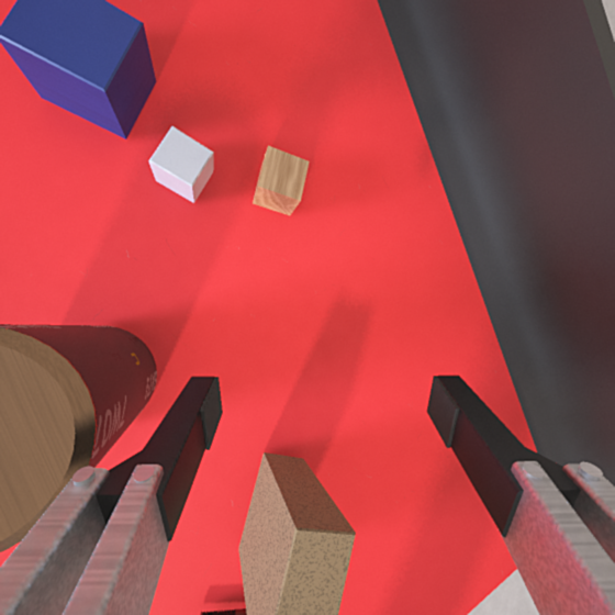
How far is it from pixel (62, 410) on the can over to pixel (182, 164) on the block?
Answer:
15.9 cm
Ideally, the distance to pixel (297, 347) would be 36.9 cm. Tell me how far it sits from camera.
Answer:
23.7 cm
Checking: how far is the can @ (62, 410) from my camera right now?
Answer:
8.9 cm
